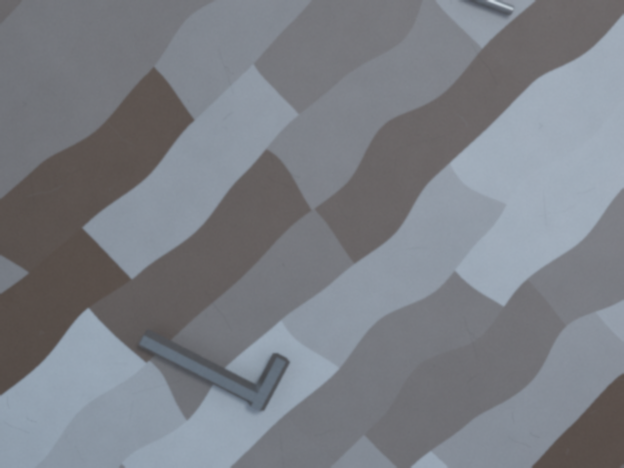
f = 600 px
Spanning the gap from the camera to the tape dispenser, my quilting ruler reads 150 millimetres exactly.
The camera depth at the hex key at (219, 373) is 251 millimetres.
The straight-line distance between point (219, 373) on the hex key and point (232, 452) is 38 millimetres.
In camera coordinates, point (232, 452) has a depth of 260 millimetres.
